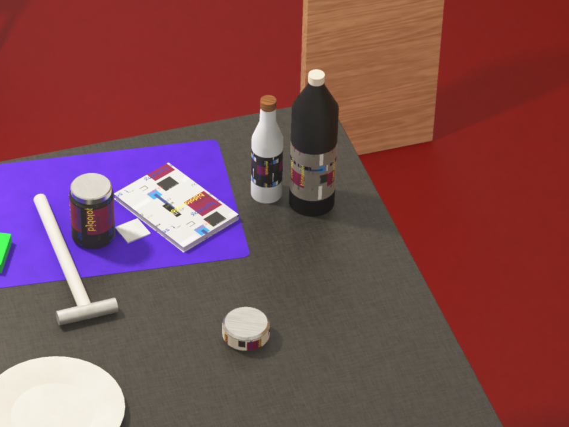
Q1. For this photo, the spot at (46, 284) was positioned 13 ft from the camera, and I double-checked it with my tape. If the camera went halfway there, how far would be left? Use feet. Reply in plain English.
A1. That would be 6.5 ft.

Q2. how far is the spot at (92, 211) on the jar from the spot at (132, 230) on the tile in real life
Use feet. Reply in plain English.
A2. Straight line: 0.4 ft.

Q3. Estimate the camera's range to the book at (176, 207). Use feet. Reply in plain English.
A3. The depth is 13.5 ft.

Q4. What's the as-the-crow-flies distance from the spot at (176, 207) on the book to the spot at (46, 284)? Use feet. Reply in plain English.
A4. I get 1 ft.

